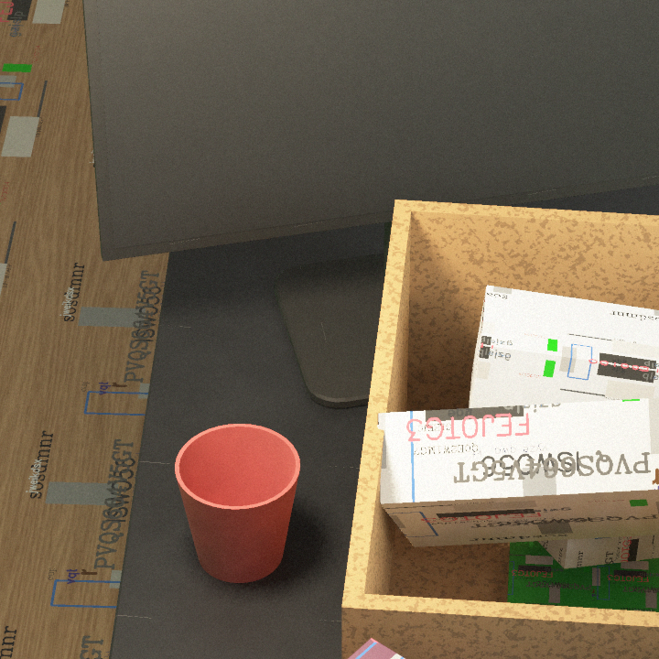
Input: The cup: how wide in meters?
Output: About 0.08 meters.
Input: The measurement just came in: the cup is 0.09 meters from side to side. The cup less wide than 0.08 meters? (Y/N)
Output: N.
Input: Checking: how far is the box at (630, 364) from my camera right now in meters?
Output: About 2.07 meters.
